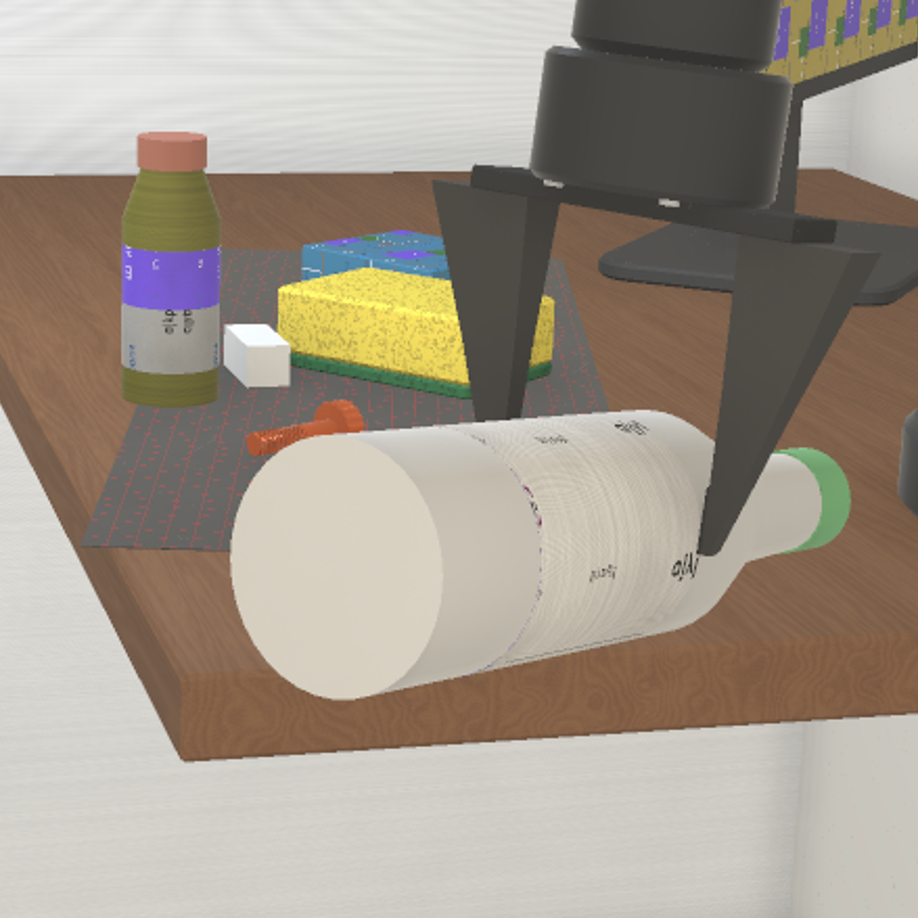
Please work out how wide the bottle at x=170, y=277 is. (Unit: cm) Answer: 4.1
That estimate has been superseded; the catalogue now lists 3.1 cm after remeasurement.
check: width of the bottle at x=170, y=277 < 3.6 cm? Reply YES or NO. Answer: YES
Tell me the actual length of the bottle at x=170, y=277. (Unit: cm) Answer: 8.8
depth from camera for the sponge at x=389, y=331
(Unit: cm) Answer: 90.3
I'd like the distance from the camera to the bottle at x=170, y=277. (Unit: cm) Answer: 85.6
